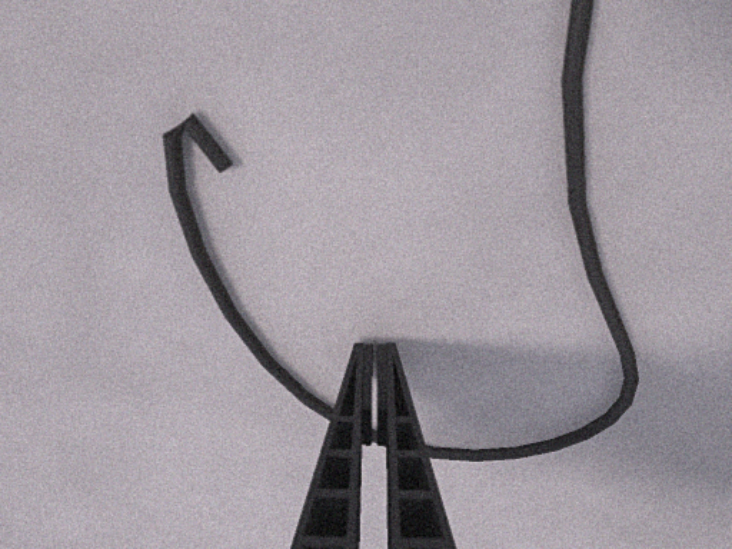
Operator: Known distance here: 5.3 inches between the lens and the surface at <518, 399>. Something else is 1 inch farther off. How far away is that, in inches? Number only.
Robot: 6.3
